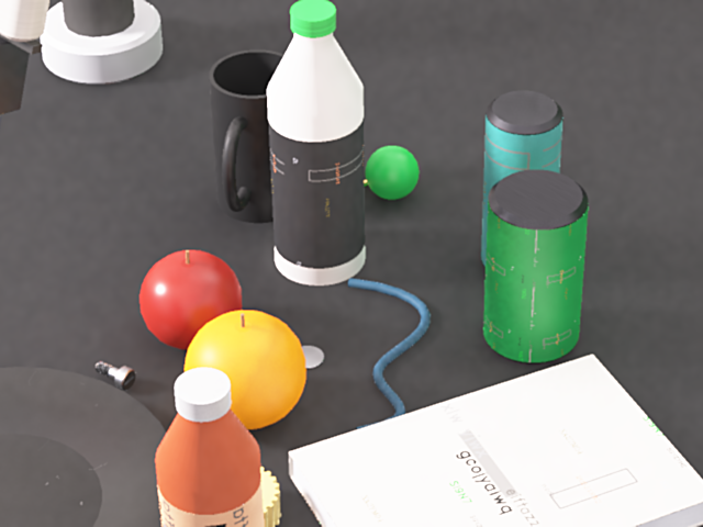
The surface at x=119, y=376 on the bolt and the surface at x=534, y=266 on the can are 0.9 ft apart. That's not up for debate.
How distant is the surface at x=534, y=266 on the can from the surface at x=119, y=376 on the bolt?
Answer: I get 0.9 ft.
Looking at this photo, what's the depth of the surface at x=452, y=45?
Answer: 5.3 ft from the camera.
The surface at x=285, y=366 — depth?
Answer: 4 ft.
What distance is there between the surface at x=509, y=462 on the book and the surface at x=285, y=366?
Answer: It comes to 0.5 ft.
